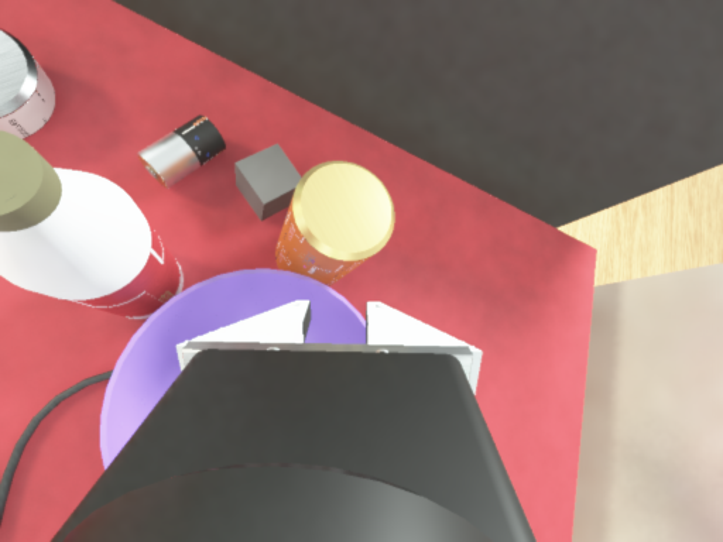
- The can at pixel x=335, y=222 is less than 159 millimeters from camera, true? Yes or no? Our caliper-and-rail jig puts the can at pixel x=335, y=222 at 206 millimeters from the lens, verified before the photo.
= no
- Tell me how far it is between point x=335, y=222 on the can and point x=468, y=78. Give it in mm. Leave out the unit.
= 261
